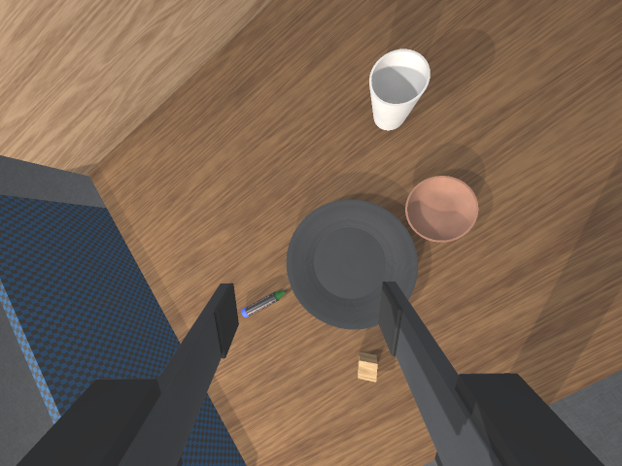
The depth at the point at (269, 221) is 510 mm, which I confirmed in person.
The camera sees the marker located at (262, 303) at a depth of 486 mm.
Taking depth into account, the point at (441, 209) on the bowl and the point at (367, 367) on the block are 327 mm apart.
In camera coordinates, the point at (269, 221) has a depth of 510 mm.
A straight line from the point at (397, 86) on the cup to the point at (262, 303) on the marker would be 496 mm long.
